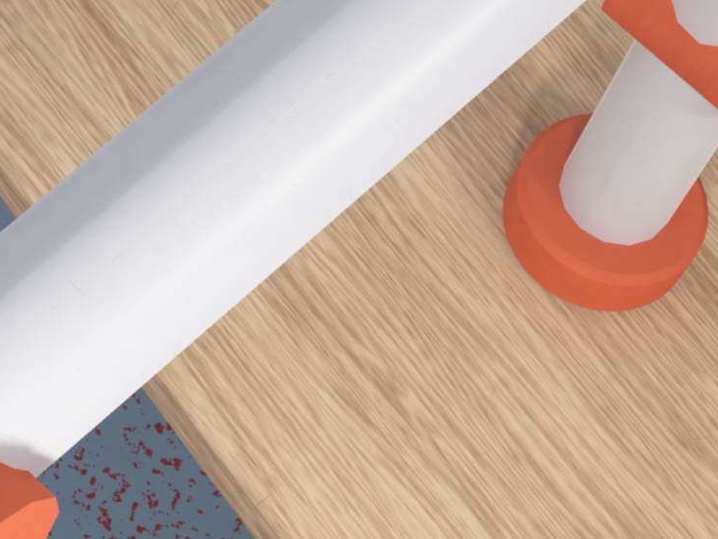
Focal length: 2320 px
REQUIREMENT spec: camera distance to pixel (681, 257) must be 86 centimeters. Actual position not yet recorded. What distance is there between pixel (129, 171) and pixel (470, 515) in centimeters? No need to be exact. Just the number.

50

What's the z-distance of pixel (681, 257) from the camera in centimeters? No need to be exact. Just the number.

113

